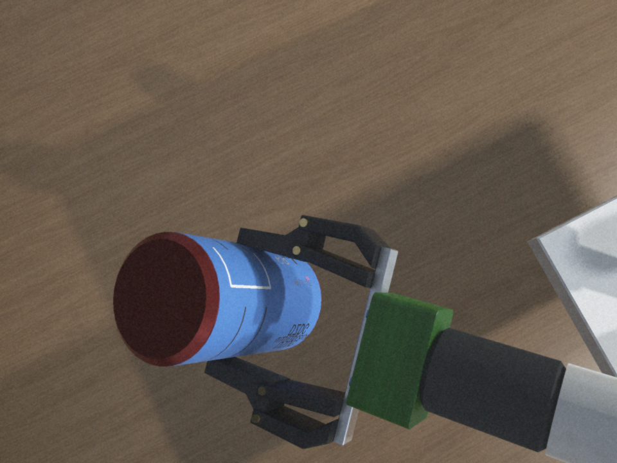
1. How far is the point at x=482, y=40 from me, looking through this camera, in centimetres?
144.9 centimeters
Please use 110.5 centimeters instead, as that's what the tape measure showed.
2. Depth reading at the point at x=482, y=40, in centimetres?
110.5 centimeters
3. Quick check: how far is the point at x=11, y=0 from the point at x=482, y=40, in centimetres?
90.6 centimeters
